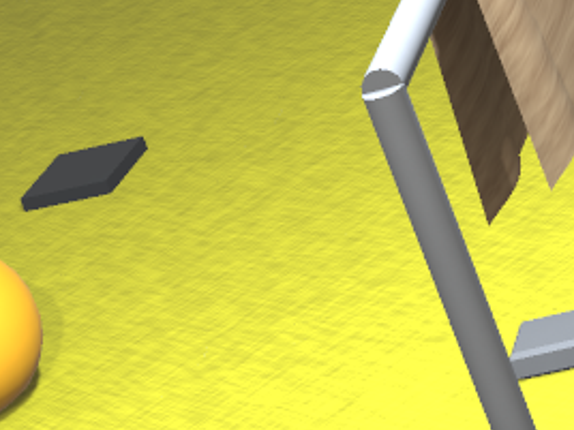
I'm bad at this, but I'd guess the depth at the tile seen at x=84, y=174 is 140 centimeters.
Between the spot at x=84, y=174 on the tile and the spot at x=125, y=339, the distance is 22.1 centimeters.
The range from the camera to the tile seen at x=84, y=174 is 153.9 centimeters.
